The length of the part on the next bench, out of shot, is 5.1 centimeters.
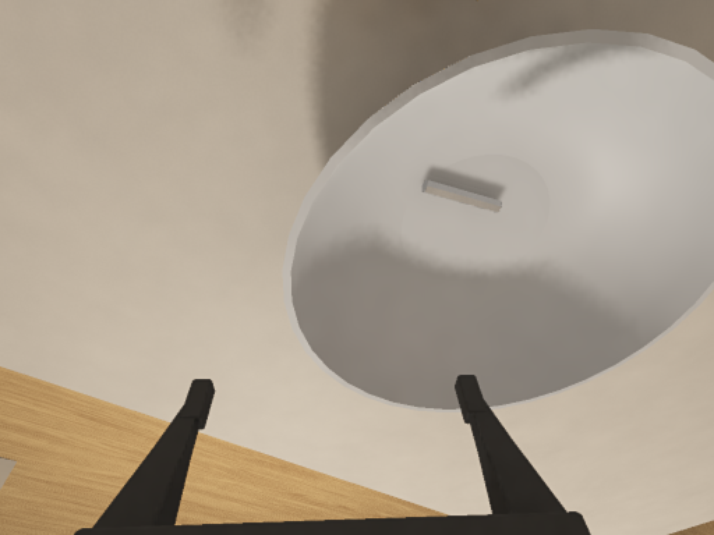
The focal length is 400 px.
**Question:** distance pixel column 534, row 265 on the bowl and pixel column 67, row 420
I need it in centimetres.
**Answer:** 184.5 centimeters

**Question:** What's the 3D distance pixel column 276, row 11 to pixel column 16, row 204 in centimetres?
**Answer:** 13.8 centimeters

